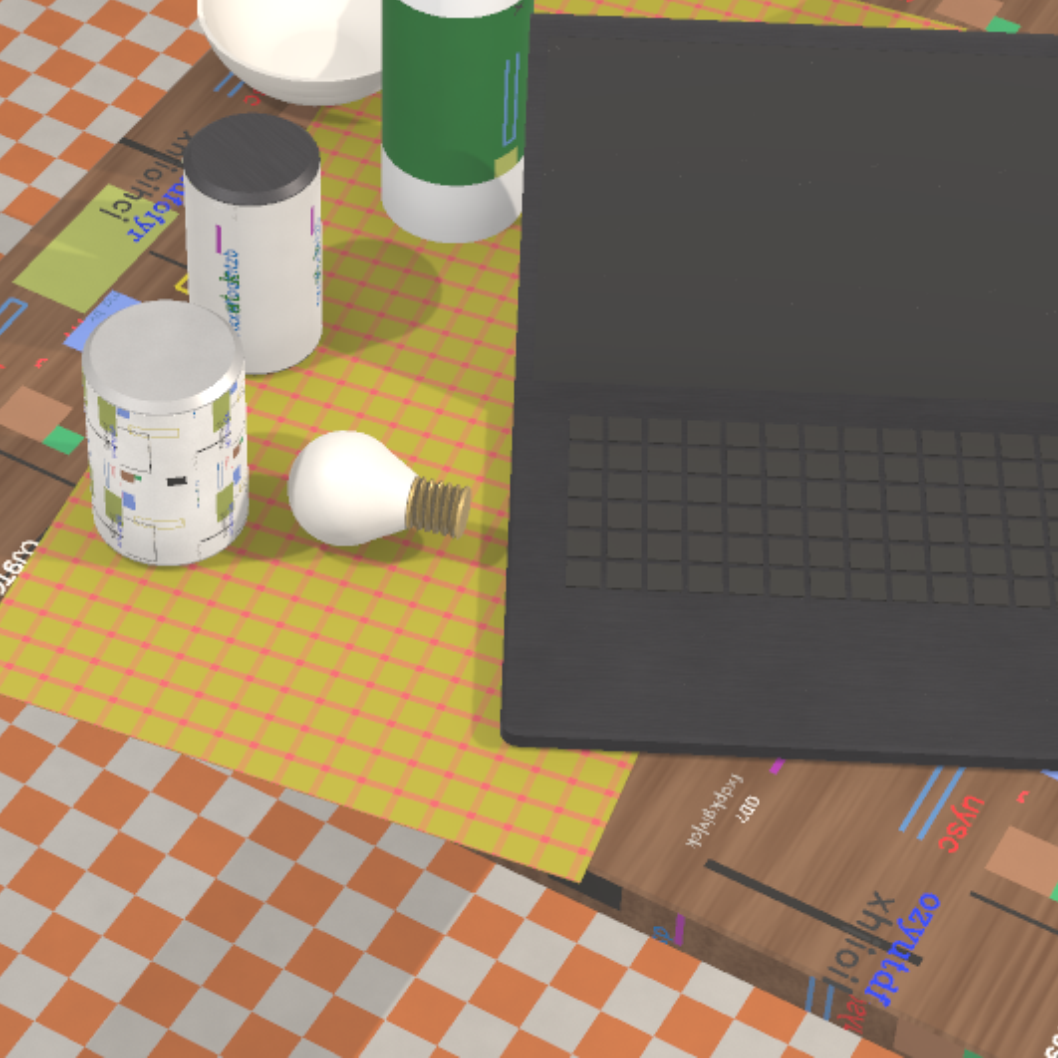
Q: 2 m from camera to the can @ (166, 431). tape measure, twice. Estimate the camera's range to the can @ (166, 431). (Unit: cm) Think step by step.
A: Depth ≈ 200.0 cm (given)
So the depth is 200.0 cm.
